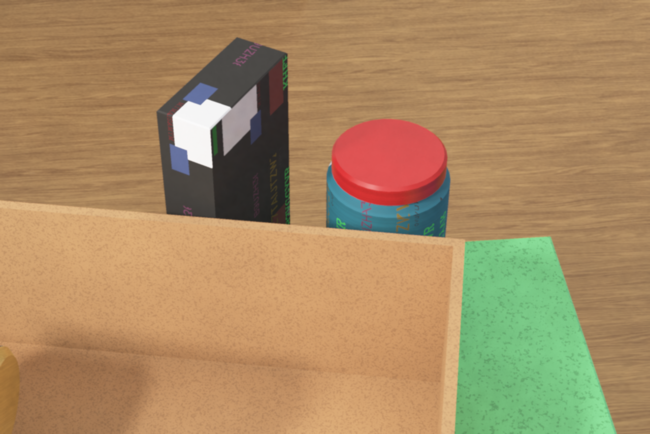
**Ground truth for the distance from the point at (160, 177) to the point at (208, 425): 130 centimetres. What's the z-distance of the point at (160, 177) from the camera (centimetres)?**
213.9 centimetres

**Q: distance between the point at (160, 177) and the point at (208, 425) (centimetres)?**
130 centimetres

